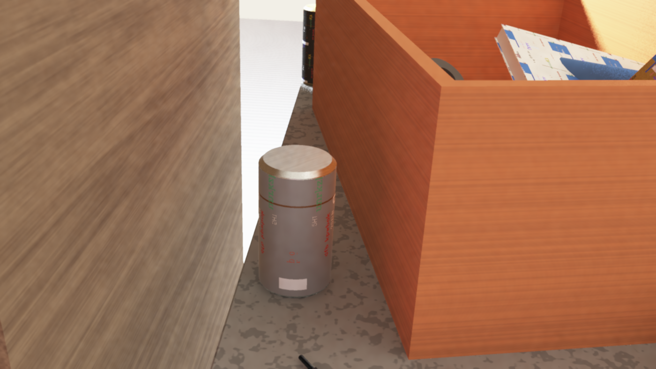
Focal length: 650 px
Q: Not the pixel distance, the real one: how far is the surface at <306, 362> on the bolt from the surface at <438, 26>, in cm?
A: about 65.9 centimetres
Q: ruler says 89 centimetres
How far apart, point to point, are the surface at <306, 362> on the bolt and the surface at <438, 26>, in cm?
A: 89 centimetres
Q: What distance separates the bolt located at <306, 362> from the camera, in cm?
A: about 66.6 centimetres
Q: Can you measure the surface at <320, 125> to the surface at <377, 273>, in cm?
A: about 52.9 centimetres
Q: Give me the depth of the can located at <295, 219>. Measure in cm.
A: about 72.5 centimetres
